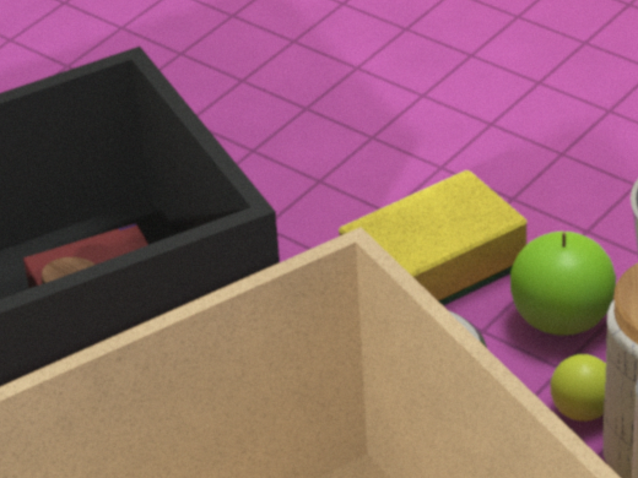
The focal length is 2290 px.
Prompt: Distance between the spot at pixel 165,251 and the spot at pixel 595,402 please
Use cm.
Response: About 27 cm

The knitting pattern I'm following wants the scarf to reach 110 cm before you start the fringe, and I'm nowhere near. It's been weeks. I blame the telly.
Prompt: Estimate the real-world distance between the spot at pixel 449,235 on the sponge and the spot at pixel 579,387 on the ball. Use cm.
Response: About 15 cm

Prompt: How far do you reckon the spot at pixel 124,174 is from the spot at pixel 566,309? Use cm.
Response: About 33 cm

